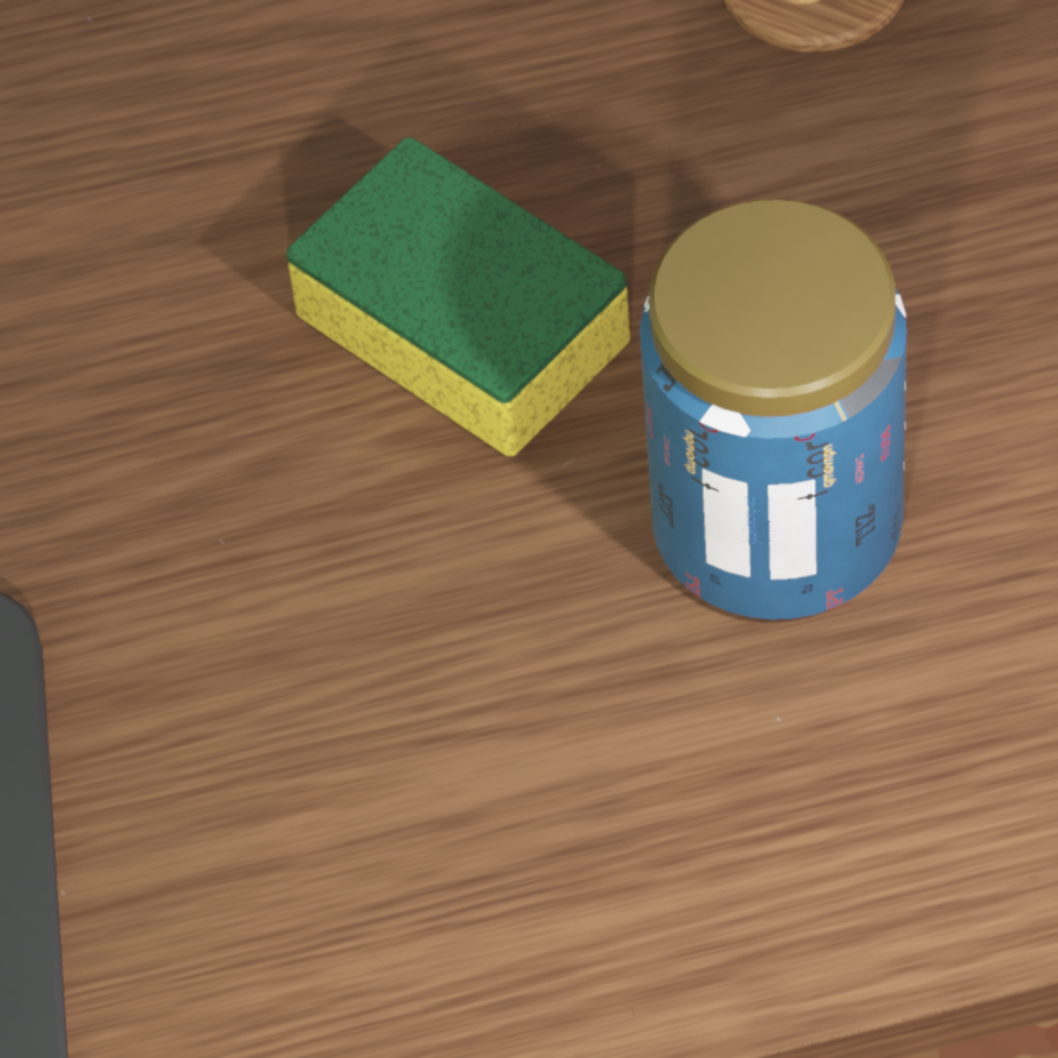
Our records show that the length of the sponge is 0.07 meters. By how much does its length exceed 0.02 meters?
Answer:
0.05 meters.
